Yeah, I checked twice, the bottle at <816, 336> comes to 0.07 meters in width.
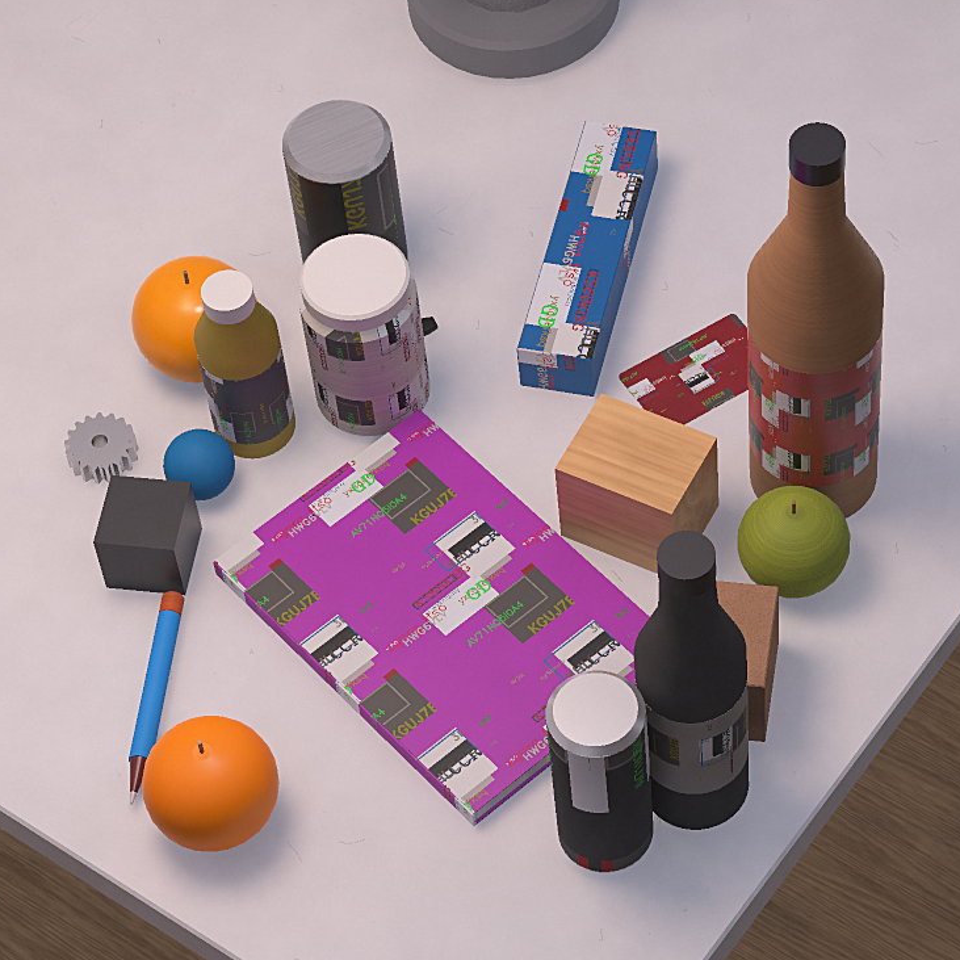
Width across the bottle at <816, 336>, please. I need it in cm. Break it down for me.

Actual size ~ 7.0 cm (from the question)
Answer: 7.0 cm
